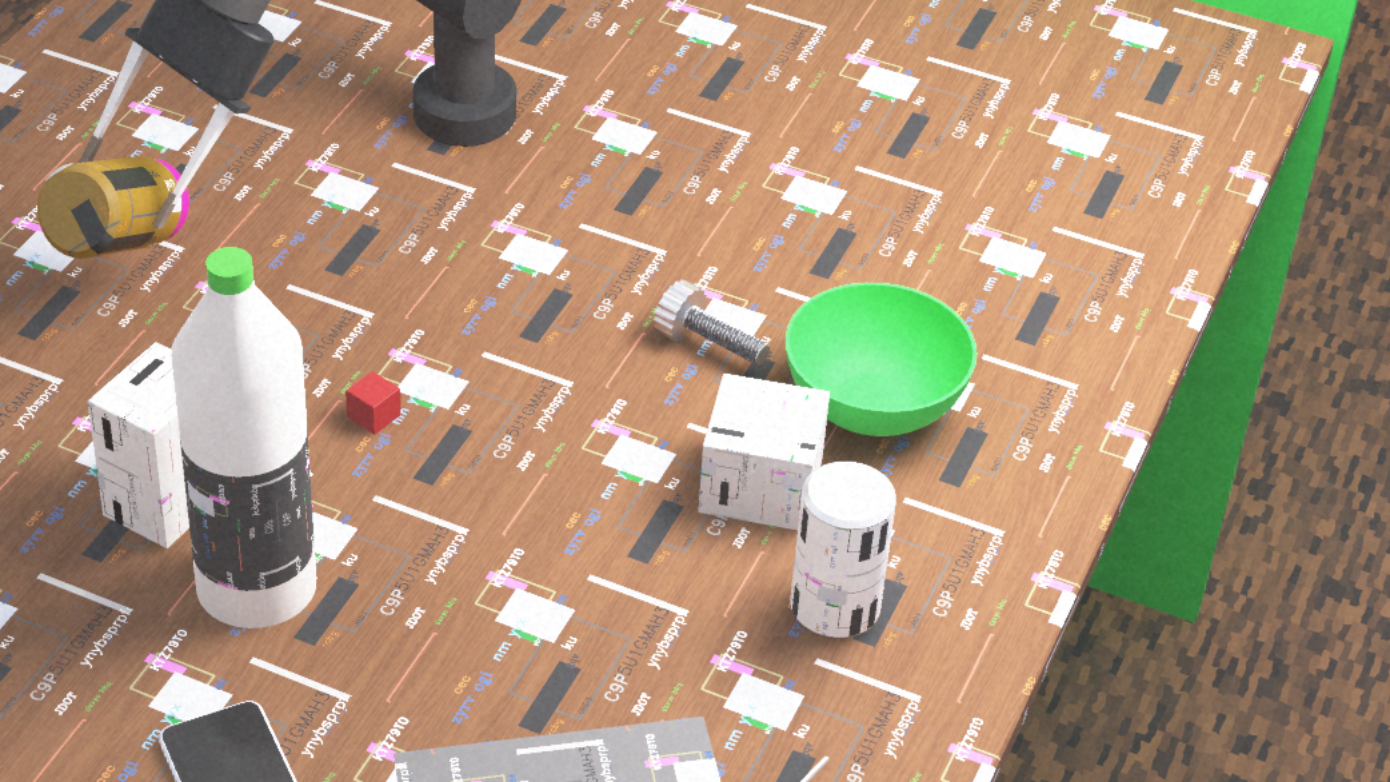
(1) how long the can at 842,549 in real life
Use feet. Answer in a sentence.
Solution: It's about 0.4 feet long.
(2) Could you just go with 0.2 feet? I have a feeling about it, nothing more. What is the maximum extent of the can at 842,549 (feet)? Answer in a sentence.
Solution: I'd say 0.4 feet.
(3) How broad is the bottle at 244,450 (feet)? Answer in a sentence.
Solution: That'd be about 0.3 feet.
